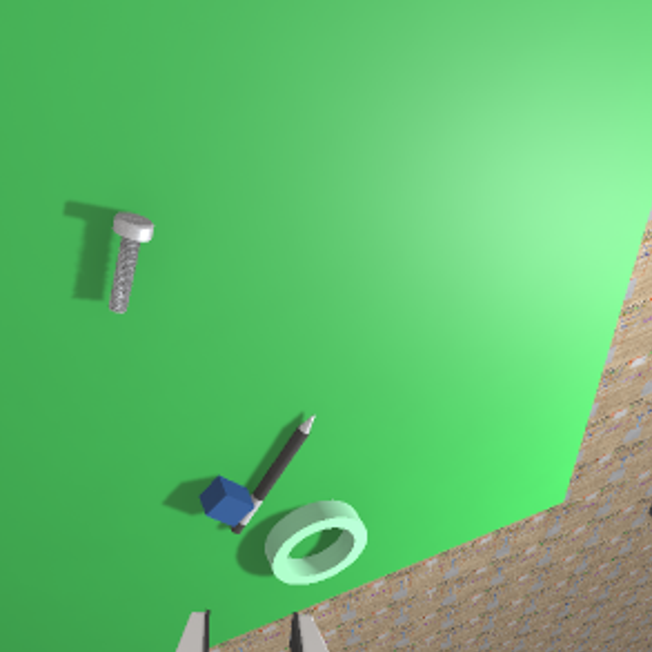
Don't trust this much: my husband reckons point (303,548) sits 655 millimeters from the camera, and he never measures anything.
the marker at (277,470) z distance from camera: 481 millimeters
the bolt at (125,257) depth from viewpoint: 328 millimeters
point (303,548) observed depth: 576 millimeters
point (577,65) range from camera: 424 millimeters
